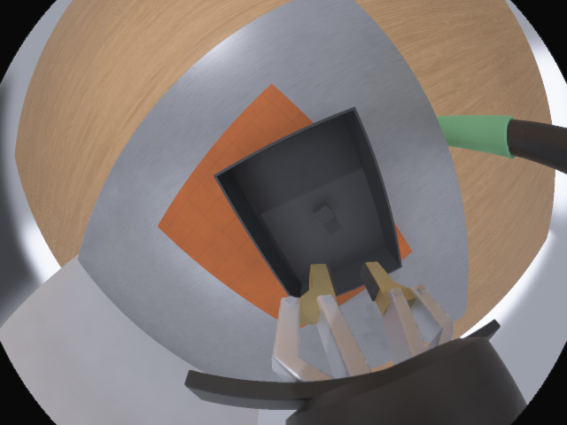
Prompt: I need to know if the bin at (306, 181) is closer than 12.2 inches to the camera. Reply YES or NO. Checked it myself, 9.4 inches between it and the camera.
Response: YES

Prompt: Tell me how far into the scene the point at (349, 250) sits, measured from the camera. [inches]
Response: The distance between the lens and the point at (349, 250) is 10.7 inches.

